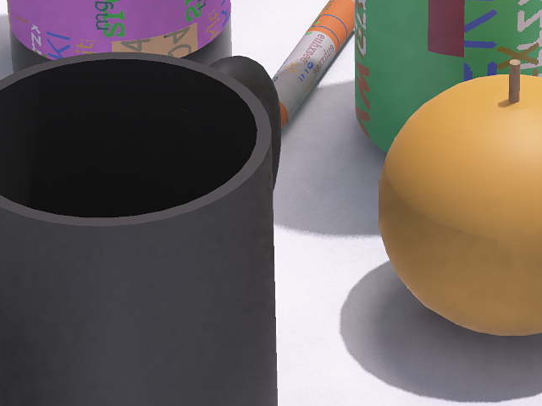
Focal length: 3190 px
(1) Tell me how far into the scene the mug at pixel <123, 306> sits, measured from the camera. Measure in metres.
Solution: approx. 0.662 metres
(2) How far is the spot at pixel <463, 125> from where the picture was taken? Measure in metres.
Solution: approx. 0.724 metres
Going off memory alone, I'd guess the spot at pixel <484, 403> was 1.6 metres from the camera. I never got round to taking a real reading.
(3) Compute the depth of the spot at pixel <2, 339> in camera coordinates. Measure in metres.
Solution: approx. 0.678 metres
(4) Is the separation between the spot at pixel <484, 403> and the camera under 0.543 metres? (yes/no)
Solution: no
